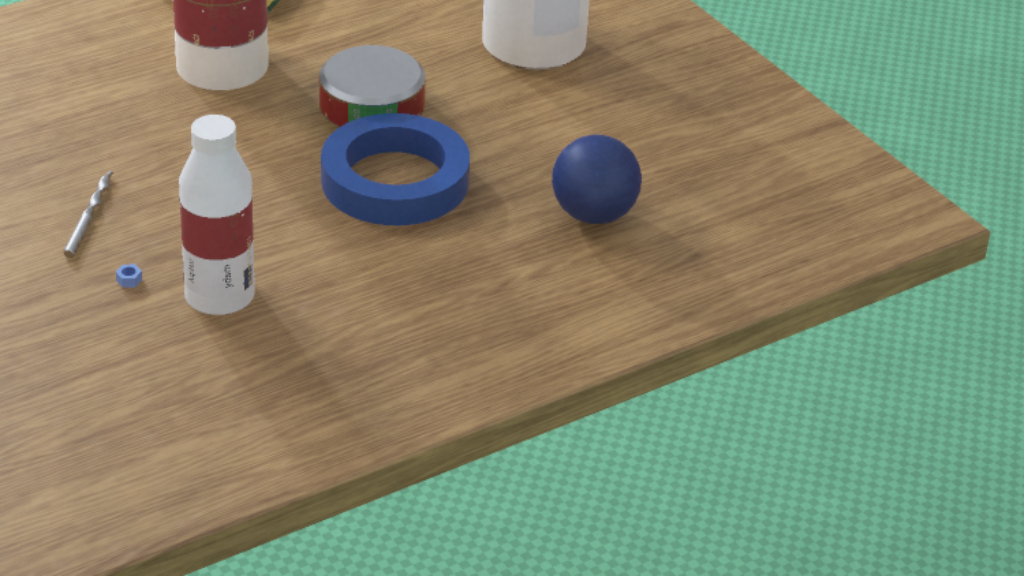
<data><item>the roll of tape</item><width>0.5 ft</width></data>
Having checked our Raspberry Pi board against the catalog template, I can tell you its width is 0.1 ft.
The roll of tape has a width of 0.5 ft.
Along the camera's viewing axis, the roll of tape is 7.4 ft out.
